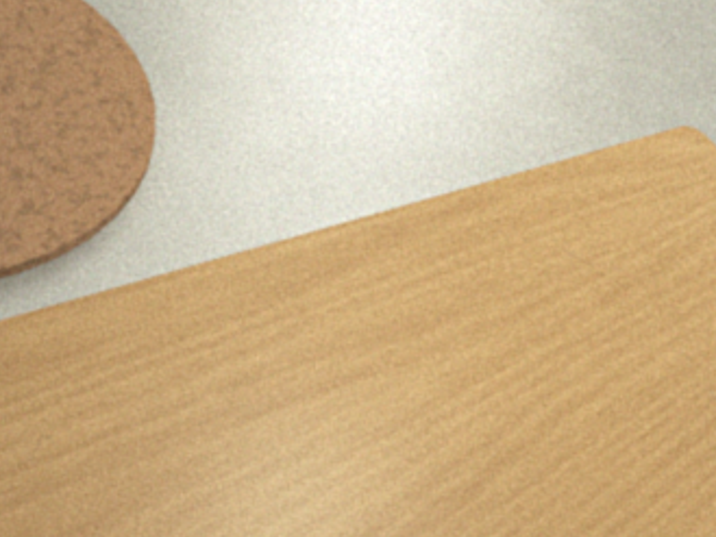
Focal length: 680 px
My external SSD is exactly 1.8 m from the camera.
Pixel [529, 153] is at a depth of 0.23 m.
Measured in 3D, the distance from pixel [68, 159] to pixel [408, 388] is 0.096 m.
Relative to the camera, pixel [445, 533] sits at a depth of 0.153 m.
